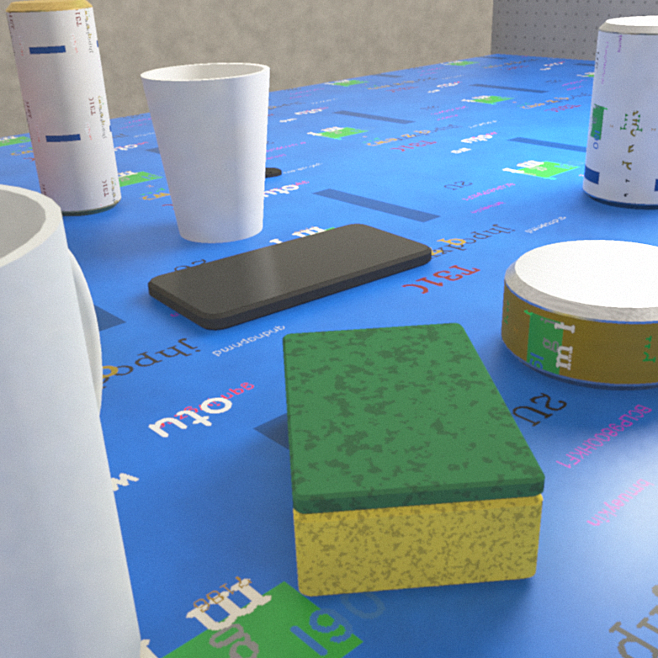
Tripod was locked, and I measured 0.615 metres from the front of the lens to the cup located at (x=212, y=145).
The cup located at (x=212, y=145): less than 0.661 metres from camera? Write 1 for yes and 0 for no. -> 1
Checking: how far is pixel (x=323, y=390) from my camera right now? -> 0.333 metres
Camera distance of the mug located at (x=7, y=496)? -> 0.191 metres
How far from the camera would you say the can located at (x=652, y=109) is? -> 0.656 metres
